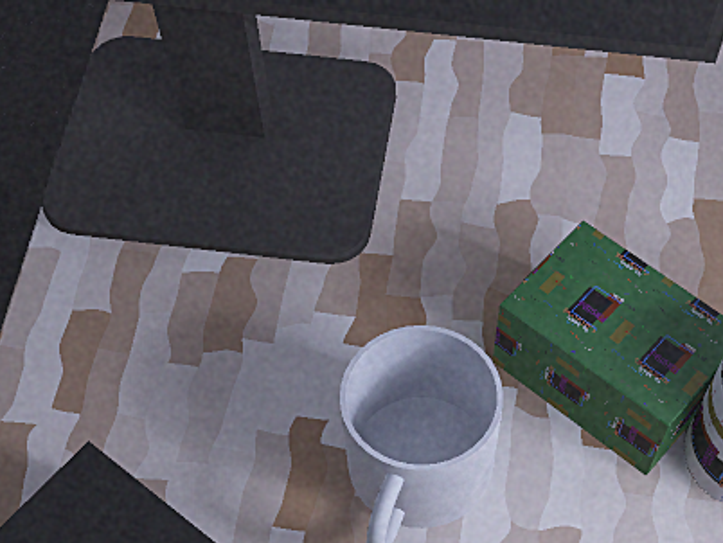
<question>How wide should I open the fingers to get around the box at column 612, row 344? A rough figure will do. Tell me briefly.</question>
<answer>The box at column 612, row 344 measures 12 cm across.</answer>
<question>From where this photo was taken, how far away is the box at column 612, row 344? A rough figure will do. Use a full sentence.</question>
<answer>The camera is separated from the box at column 612, row 344 by 64 cm.</answer>
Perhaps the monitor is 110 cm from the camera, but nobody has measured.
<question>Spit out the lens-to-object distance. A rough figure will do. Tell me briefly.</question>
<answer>The camera depth at the monitor is 78 cm.</answer>
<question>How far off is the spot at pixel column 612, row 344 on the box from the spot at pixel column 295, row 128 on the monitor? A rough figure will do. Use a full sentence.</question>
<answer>The vector from the spot at pixel column 295, row 128 on the monitor to the spot at pixel column 612, row 344 on the box has a length of 29 cm.</answer>
